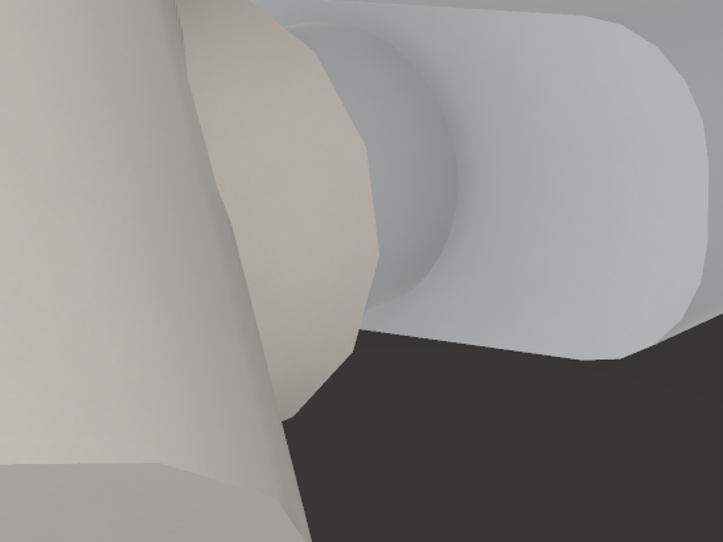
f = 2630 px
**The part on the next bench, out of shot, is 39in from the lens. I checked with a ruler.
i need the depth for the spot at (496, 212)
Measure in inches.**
17.9in.

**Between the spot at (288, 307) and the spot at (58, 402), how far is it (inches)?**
3.2in.

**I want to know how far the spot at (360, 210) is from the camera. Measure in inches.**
16.1in.

